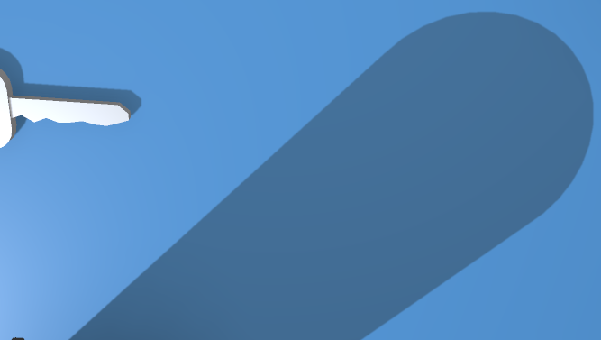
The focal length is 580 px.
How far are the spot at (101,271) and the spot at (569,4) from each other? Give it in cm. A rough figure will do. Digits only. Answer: 17
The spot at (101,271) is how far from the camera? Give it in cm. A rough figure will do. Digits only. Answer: 20
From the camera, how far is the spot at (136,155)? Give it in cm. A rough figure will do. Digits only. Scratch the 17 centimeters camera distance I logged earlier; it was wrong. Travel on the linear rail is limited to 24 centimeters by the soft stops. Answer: 18
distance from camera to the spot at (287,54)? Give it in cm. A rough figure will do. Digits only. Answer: 17
